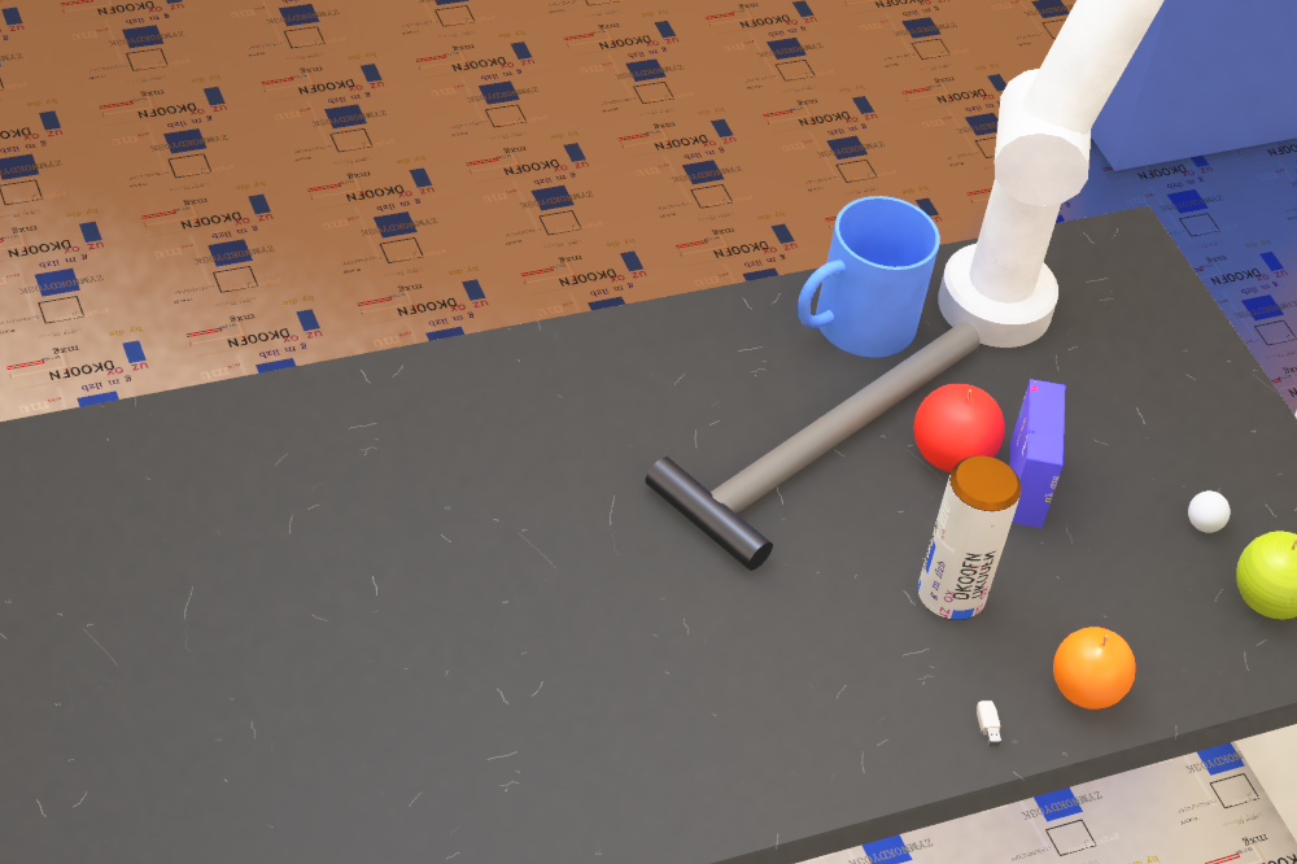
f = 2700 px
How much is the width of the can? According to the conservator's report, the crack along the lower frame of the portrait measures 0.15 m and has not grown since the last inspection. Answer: 0.05 m.
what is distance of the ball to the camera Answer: 2.11 m.
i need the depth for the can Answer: 1.96 m.
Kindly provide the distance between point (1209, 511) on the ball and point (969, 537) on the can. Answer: 0.25 m.
